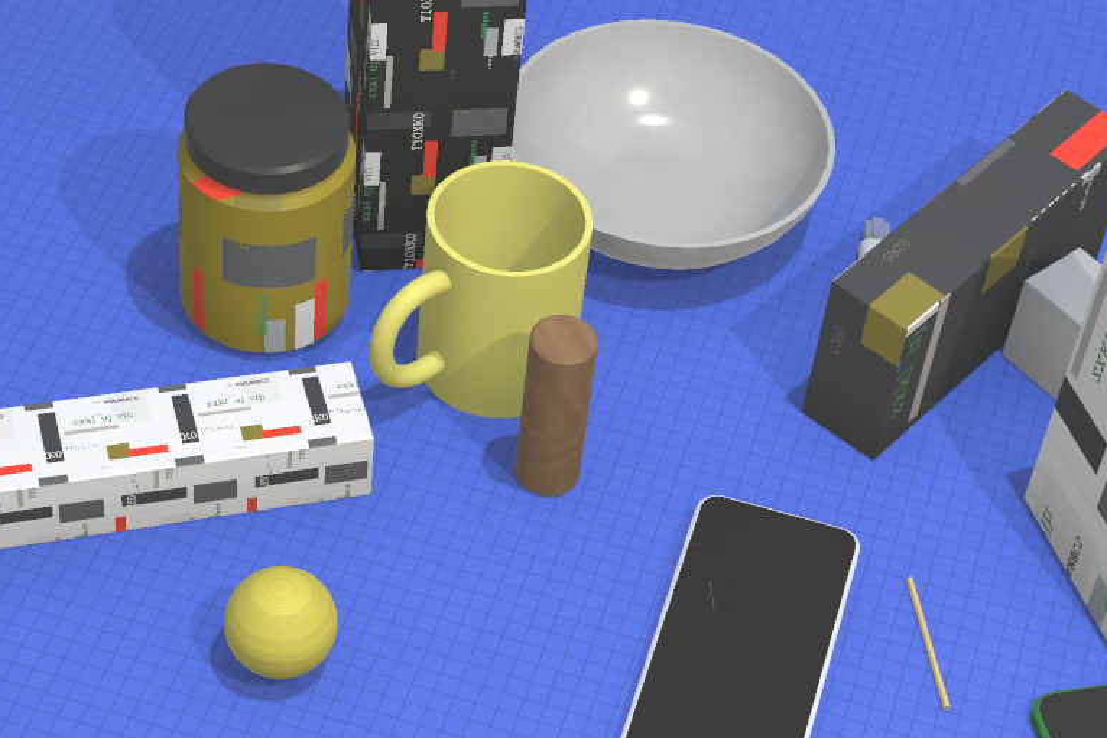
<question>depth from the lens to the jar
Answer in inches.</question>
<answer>44 inches or so.</answer>
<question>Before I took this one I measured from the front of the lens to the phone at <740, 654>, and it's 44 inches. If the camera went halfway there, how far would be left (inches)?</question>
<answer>That would be 22 inches.</answer>
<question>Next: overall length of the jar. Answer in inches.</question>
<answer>5 inches end to end.</answer>
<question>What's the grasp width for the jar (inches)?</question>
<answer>3 inches wide.</answer>
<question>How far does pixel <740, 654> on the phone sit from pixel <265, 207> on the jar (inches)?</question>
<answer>It comes to 11 inches.</answer>
